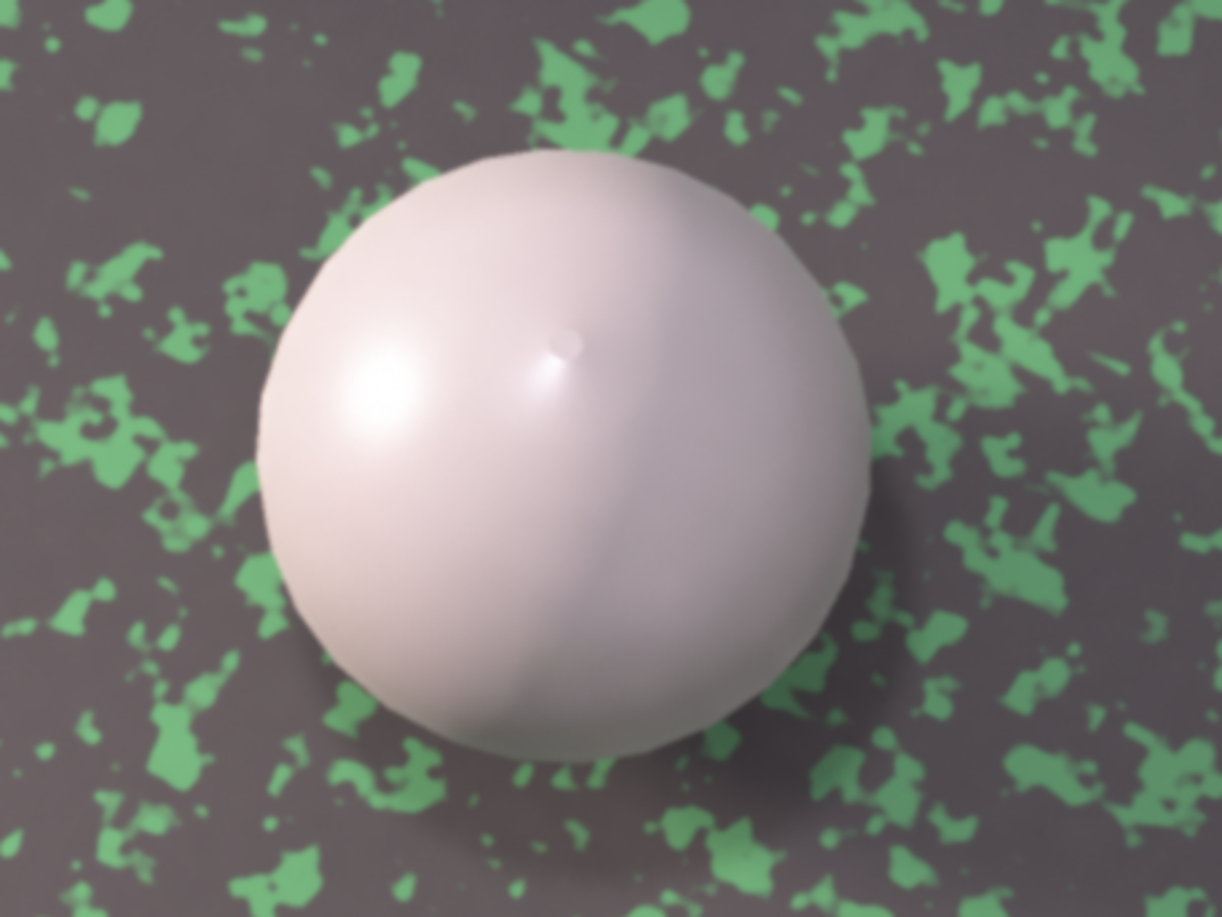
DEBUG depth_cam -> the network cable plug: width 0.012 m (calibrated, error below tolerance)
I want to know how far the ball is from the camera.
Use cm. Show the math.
Real size ≈ 6.9 cm
Edges: (292, 591), (834, 320)
Size in pixels = √((834 - 292)² + (591 - 320)²) = 606 px
Focal length ≈ 4020 px
Depth = focal length · real size / size in pixels = 4020 · 6.9 / 606 = 45.8 cm
